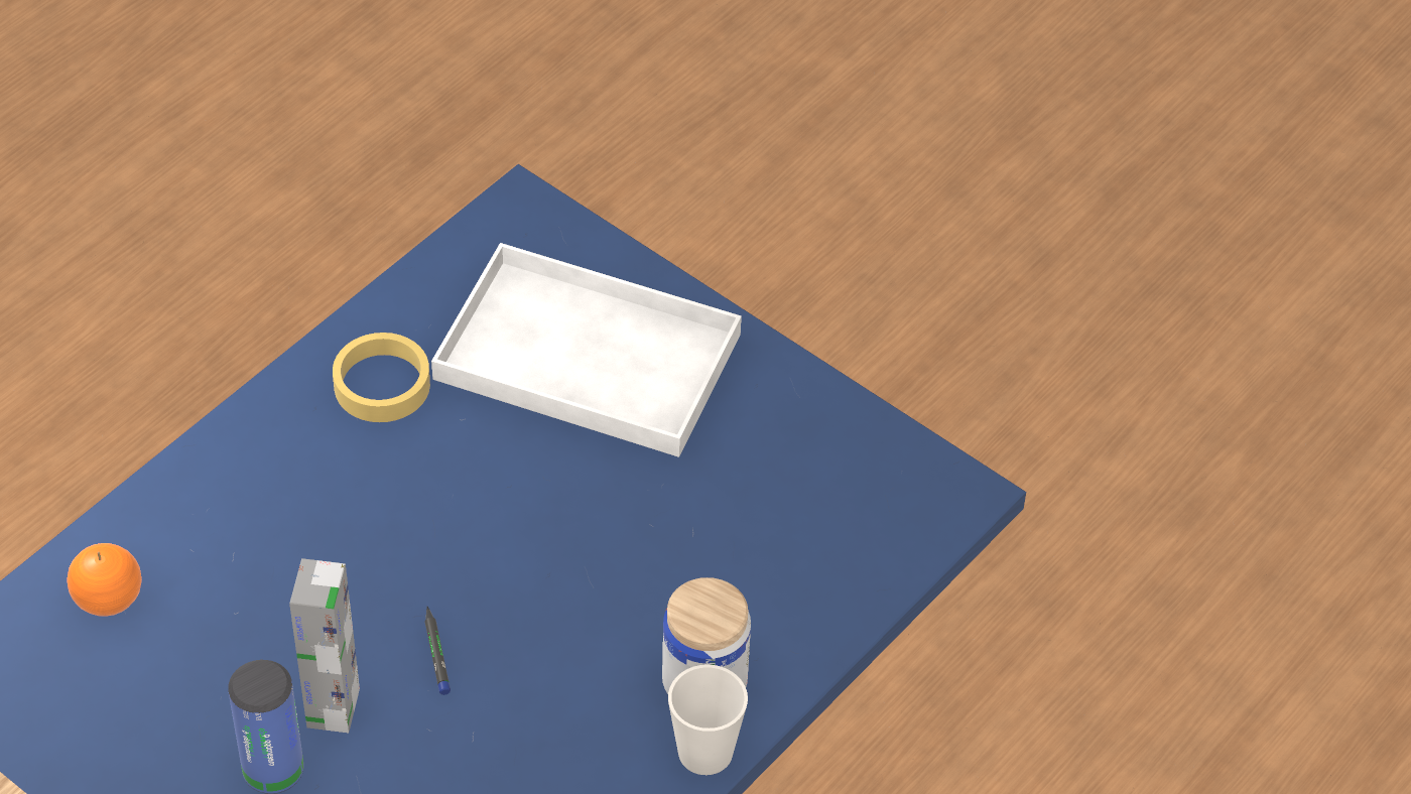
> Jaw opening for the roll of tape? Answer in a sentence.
I'd say 0.09 m.
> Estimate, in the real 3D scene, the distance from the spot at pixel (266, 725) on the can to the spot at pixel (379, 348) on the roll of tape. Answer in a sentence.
That's roughly 0.51 m.
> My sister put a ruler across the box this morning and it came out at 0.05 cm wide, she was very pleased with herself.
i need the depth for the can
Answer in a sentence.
The camera is 2.55 m from the can.
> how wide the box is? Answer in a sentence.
That 0.05 cm doesn't fit this picture. I'd estimate 0.05 m.
